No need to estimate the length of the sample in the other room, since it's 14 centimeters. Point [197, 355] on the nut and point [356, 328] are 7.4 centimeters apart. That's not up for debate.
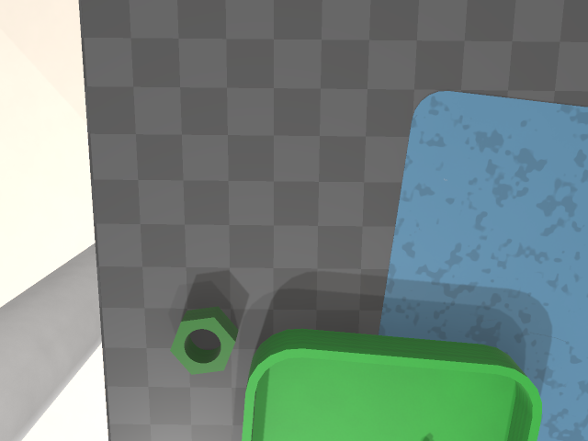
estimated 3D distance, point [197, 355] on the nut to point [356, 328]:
7.4 centimeters.
